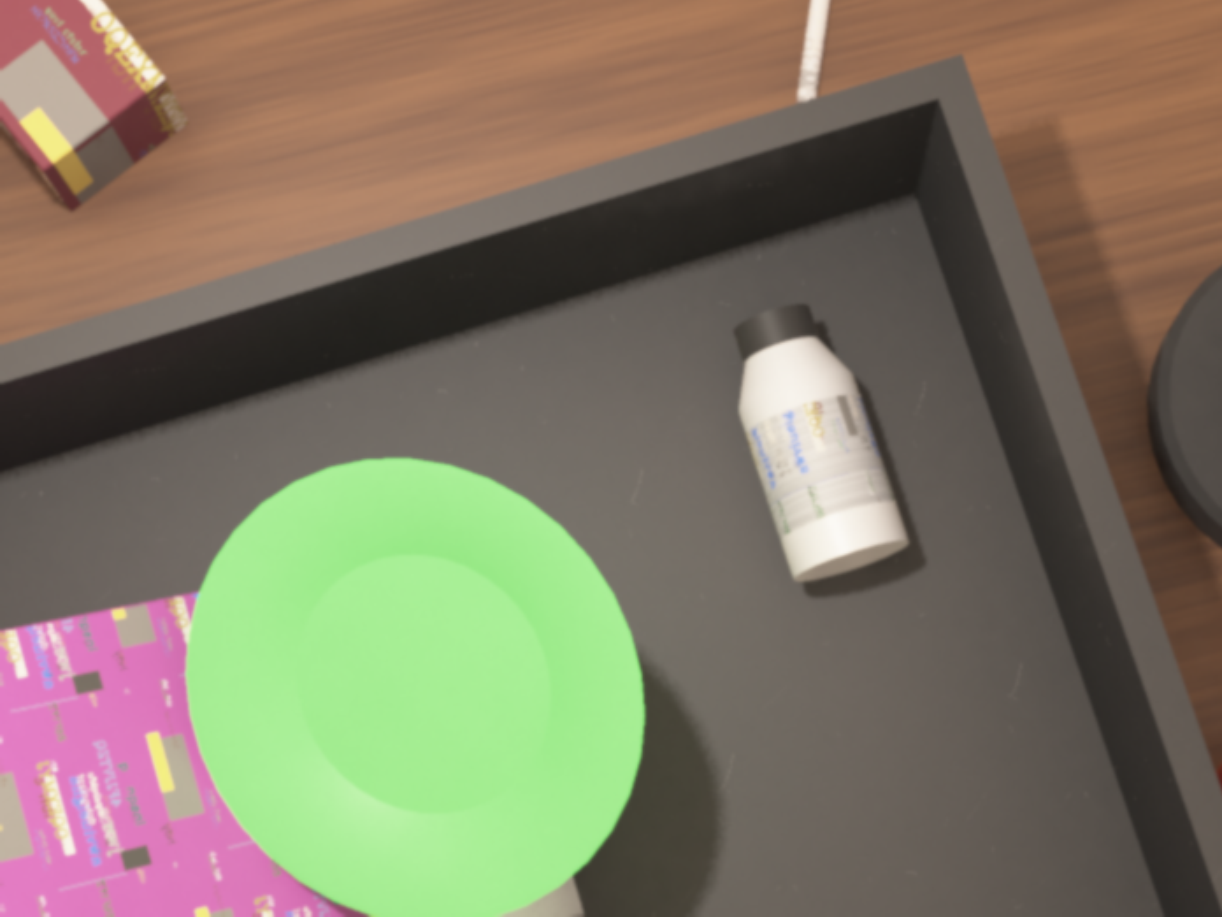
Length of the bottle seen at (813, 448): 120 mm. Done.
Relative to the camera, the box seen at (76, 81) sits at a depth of 1377 mm.
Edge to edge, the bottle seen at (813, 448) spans 53 mm.
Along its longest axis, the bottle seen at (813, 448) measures 120 mm.
